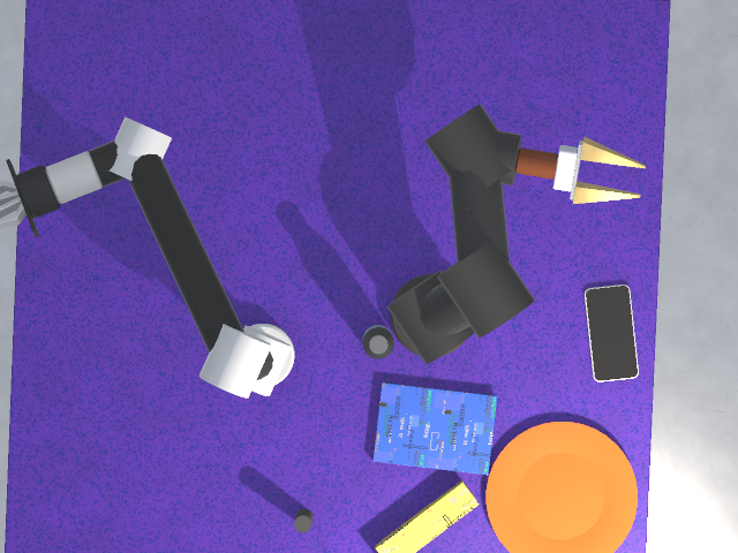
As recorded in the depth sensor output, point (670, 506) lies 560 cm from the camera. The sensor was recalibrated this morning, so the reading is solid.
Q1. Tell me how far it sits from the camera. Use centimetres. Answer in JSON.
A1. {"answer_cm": 560}

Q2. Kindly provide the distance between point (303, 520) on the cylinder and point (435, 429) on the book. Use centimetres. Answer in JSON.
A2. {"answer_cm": 37}

